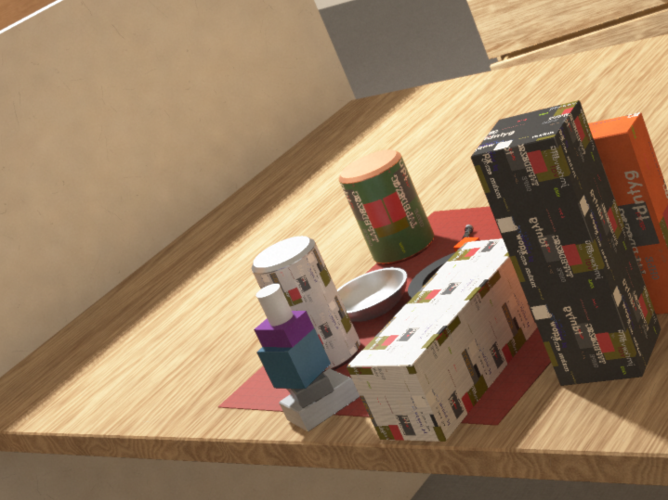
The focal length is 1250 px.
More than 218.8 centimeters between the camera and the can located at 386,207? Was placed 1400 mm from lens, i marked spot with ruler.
No
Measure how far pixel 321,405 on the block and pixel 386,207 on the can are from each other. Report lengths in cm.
I get 32.2 centimeters.
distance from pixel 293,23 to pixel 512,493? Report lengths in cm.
I get 88.2 centimeters.
